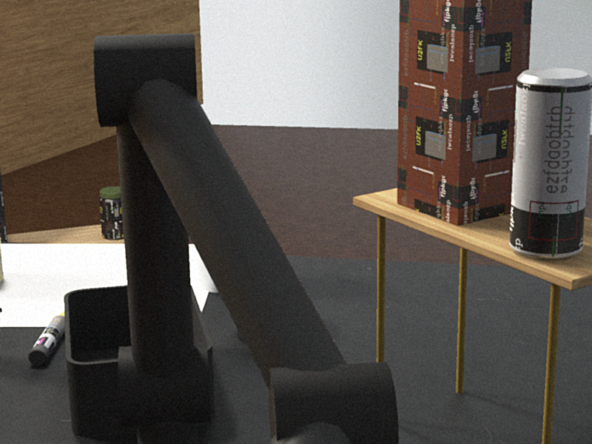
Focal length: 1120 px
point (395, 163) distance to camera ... 5124 mm
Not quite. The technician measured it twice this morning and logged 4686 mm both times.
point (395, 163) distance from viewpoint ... 4686 mm
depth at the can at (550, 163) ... 720 mm
